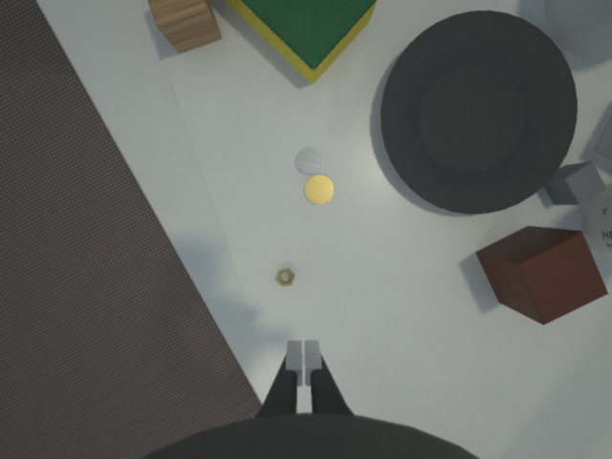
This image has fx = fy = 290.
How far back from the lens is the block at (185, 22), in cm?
~19.5cm
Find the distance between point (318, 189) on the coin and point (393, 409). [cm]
~20.1cm
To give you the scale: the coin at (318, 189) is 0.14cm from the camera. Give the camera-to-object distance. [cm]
That 0.14cm doesn't fit this picture. I'd estimate 23.4cm.
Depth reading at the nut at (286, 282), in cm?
~23.8cm
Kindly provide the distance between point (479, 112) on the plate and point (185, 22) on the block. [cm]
~22.5cm
